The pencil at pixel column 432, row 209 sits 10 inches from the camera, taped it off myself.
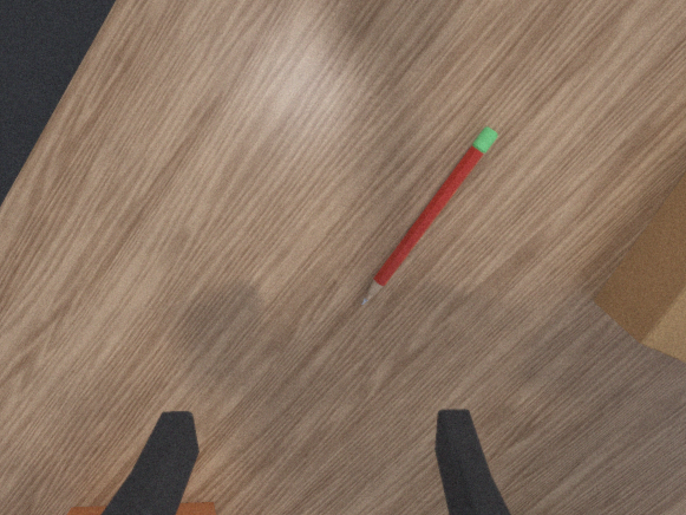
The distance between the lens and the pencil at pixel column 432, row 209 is 10 inches.
